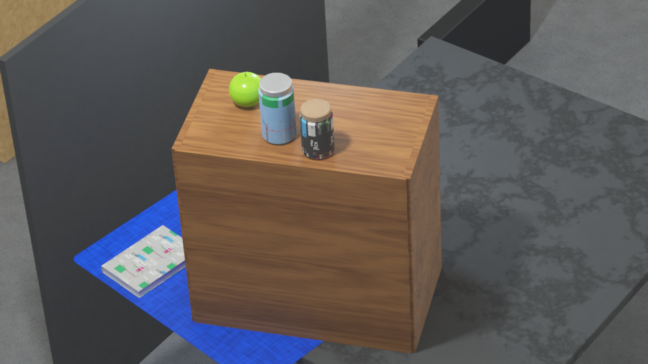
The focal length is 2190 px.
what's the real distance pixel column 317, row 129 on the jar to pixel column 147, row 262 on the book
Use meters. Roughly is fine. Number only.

0.7

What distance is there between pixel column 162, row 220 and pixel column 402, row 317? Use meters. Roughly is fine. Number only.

0.7

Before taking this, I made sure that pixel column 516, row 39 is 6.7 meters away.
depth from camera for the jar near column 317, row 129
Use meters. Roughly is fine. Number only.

4.5

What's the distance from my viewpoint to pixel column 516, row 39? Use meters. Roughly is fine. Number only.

6.7

